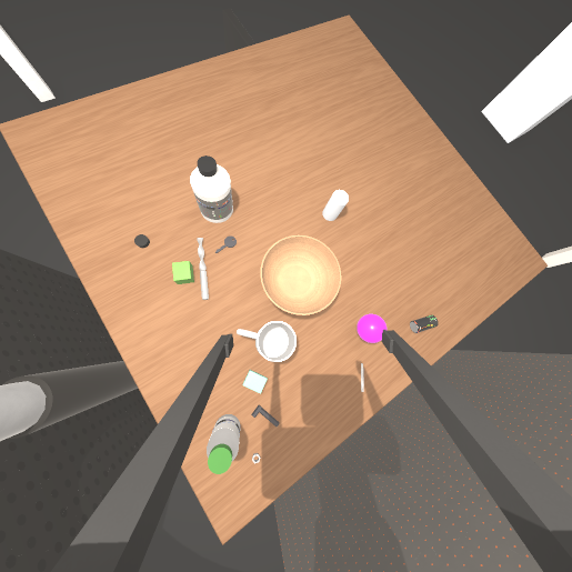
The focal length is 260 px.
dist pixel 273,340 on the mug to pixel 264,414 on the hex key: 0.13 m
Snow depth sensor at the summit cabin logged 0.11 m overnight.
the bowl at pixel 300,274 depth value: 0.546 m
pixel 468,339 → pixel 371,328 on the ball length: 1.25 m
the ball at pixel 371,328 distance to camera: 0.492 m
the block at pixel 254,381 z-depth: 0.476 m
